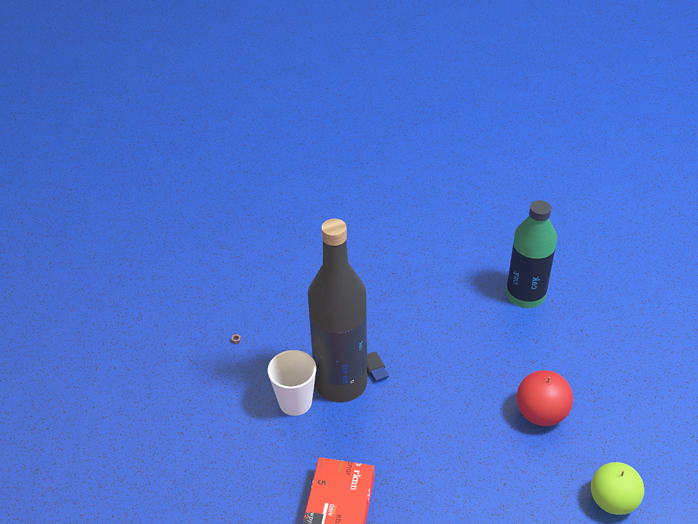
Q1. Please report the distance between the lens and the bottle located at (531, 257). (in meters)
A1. Roughly 1.31 metres

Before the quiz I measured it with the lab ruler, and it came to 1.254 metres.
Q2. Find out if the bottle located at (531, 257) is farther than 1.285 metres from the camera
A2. No

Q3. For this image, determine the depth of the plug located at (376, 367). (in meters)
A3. Roughly 1.24 metres

